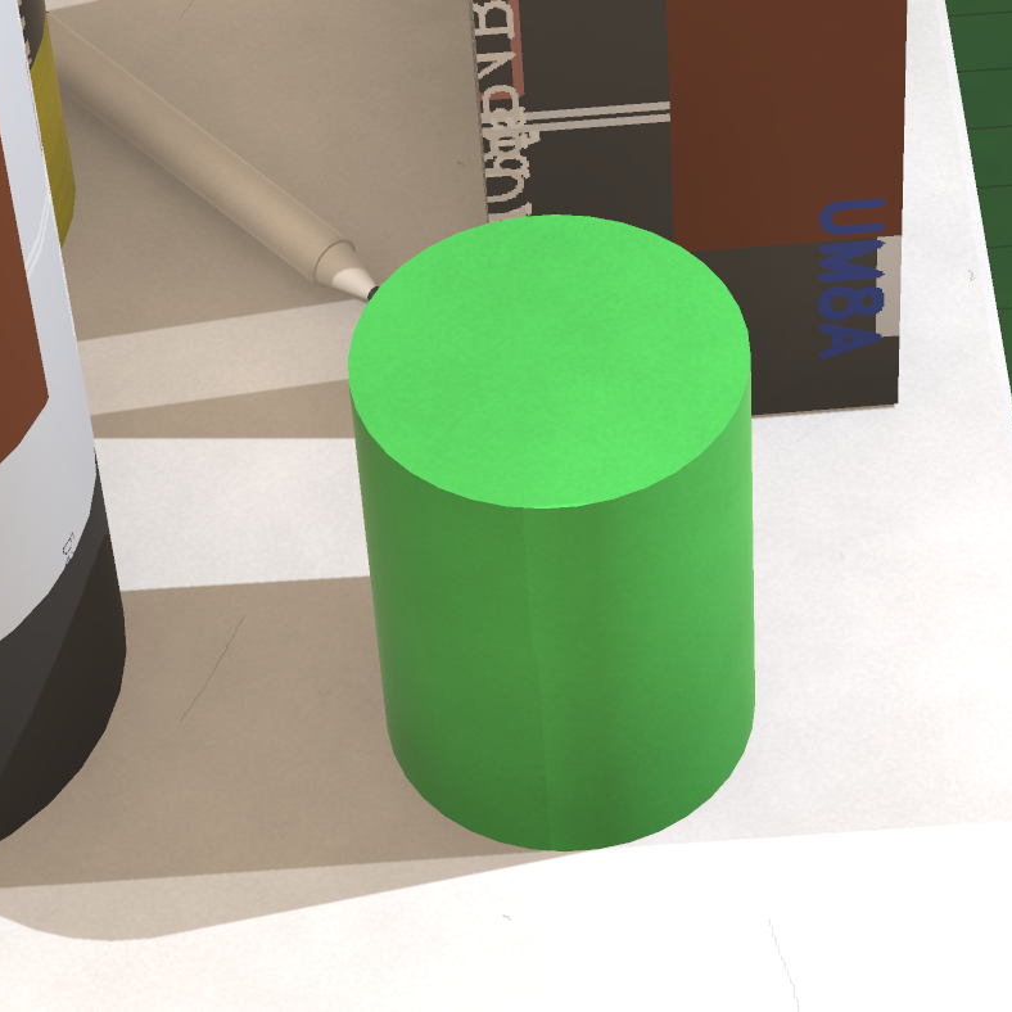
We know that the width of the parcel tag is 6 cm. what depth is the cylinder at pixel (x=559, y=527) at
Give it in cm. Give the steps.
Real size ≈ 5.3 cm
Endpoints: (366, 535), (751, 530)
Size in the image = √((751 - 366)² + (535 - 530)²) = 385 px
Focal length ≈ 4520 px
Distance from the camera = focal length × real size / size in the image = 4520 × 5.3 / 385 = 62.2 cm
